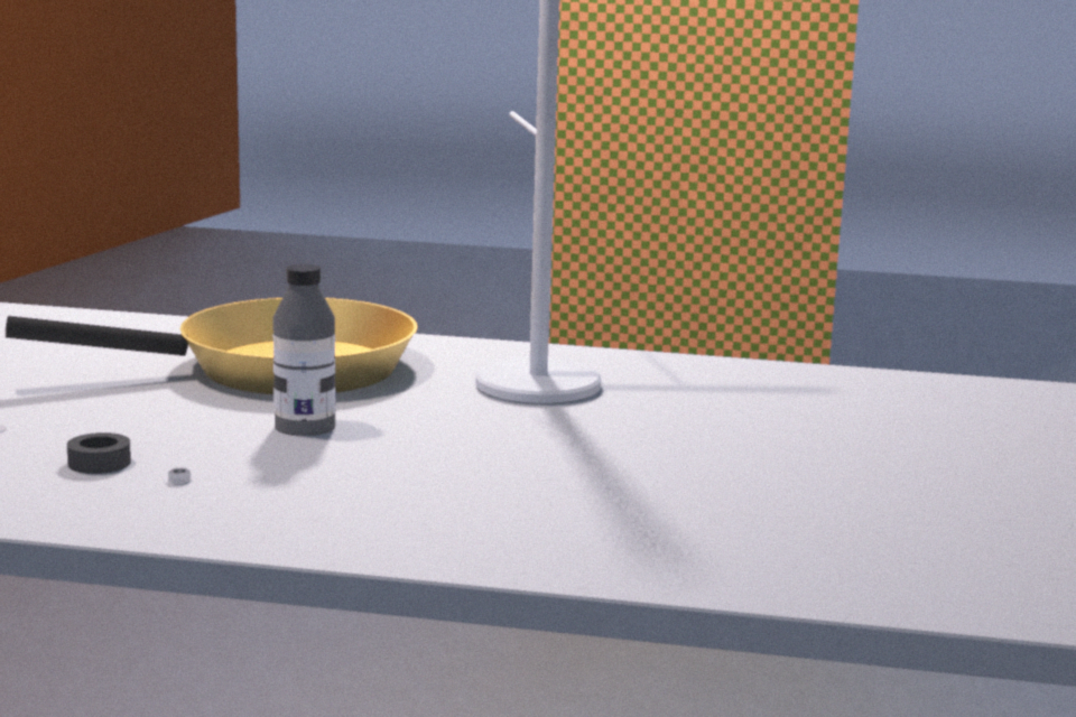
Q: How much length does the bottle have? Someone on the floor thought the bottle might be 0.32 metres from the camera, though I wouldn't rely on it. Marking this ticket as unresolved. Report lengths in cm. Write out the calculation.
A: Depth ≈ 145.2 cm
Opposite edges: (304, 264), (304, 435)
Size in pixels = 435 - 264 = 171 px
Focal length ≈ 1630 px
True size = depth * size in pixels / focal length = 145.2 * 171 / 1630 = 15.2 cm
